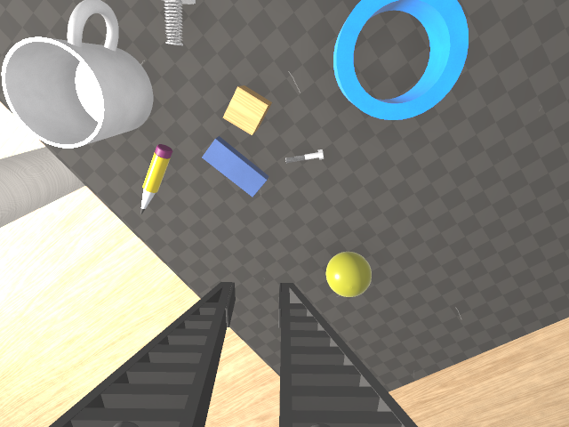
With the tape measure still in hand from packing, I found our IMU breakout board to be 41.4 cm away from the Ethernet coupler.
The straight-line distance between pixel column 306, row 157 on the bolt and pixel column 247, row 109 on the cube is 7.9 cm.
